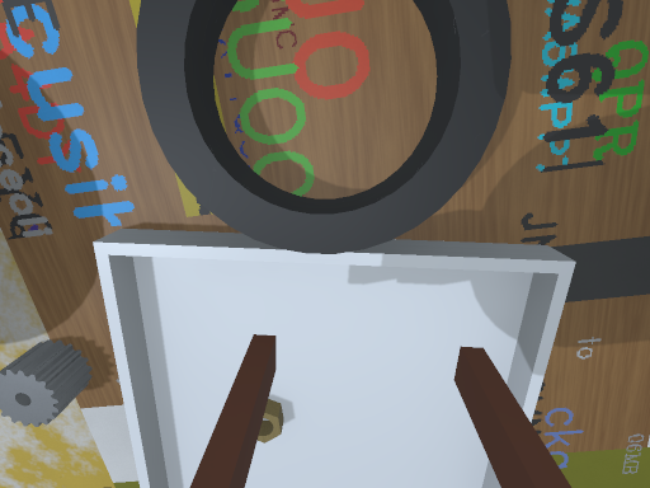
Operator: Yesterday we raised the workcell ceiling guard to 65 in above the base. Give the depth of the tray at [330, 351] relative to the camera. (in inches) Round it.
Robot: 6
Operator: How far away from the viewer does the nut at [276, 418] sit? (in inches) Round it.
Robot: 6
